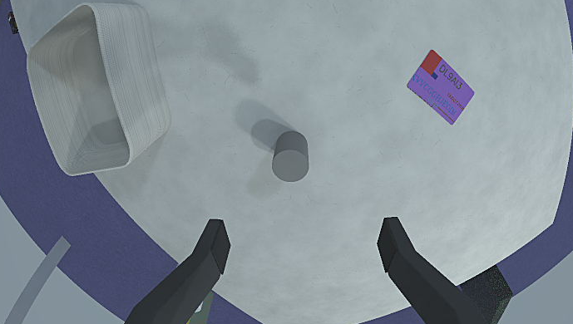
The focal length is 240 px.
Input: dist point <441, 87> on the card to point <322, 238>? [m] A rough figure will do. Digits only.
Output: 0.27
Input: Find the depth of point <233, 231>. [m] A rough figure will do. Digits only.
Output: 0.35
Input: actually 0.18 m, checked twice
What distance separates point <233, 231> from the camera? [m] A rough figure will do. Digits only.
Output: 0.18
